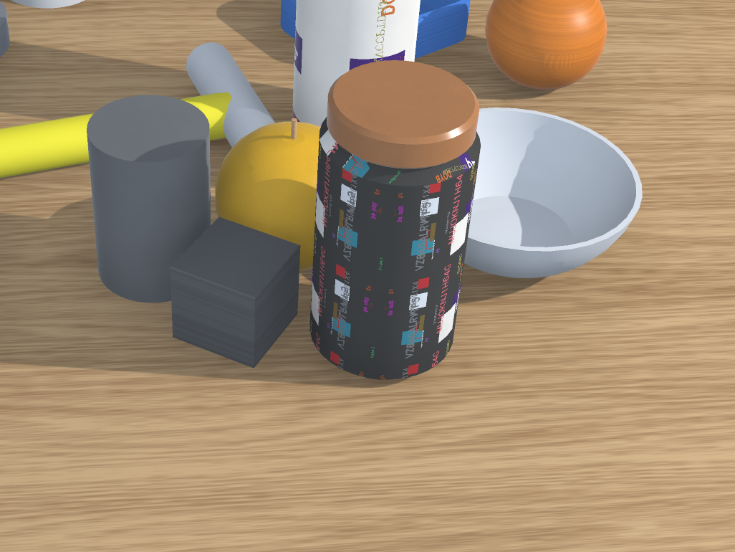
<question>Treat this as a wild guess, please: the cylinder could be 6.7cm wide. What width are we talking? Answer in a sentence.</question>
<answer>Edge to edge, the cylinder spans 5.3cm.</answer>
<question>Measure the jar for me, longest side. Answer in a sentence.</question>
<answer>Along its longest axis, the jar measures 14cm.</answer>
